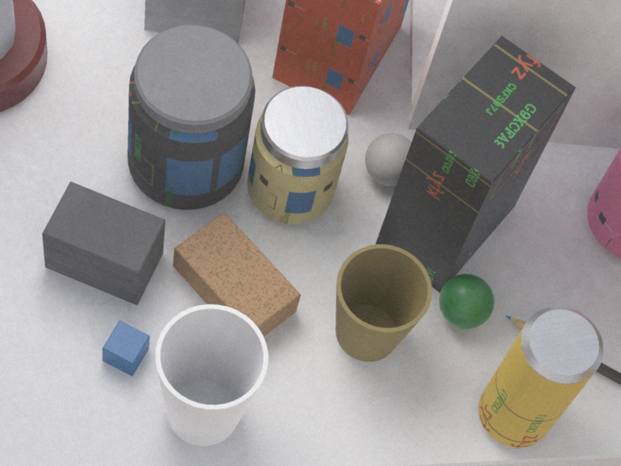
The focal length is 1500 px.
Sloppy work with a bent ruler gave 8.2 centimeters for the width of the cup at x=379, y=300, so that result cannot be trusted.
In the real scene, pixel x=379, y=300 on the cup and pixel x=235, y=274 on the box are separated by 10.8 centimeters, point to point.
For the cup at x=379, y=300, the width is 6.4 centimeters.
